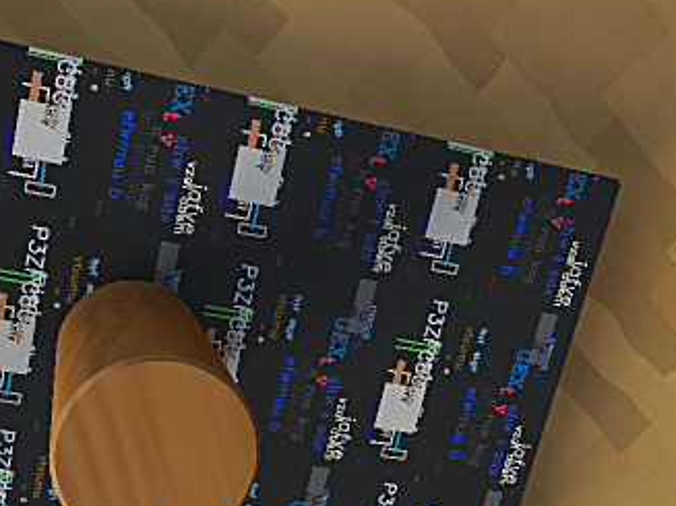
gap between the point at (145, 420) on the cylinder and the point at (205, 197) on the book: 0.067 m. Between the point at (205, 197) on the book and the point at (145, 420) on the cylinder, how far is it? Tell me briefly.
Using the given value, 0.067 m.
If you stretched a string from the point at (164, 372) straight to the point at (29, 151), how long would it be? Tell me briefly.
Straight line: 0.069 m.
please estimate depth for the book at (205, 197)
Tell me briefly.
It's 0.171 m away.
